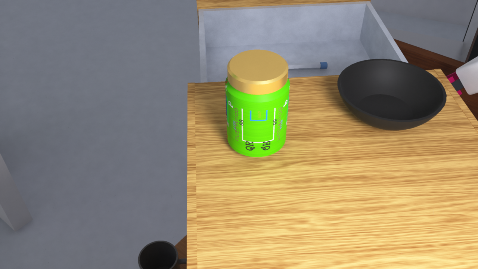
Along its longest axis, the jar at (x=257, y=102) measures 10.4 cm.
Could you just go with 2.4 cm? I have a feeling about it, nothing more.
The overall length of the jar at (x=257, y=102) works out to 10.4 cm.
